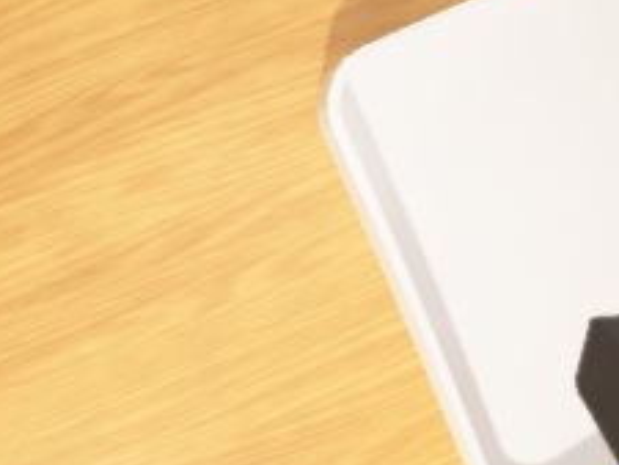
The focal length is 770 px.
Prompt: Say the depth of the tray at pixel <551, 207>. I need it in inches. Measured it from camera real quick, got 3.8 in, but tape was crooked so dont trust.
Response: Its depth is about 14.4 in.

